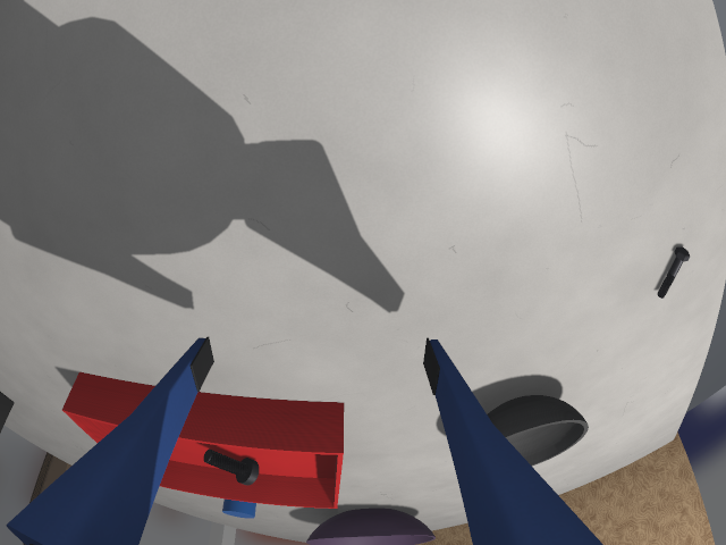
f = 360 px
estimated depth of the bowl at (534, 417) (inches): 6.7
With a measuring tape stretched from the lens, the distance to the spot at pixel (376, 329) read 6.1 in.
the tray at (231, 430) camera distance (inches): 6.9
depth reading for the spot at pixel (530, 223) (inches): 4.8
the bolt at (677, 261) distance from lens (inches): 5.1
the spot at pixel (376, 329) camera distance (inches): 6.1
